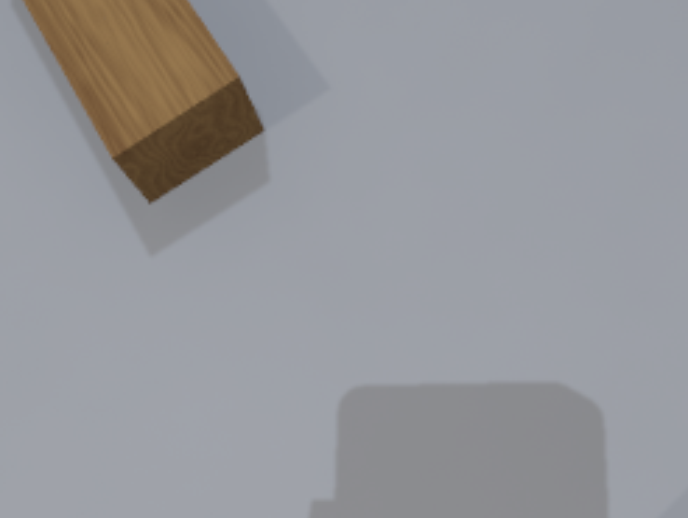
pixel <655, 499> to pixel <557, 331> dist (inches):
1.8
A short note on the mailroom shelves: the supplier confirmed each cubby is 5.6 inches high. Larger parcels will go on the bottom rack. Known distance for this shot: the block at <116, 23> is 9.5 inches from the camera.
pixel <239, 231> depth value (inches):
9.5
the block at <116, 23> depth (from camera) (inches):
9.5
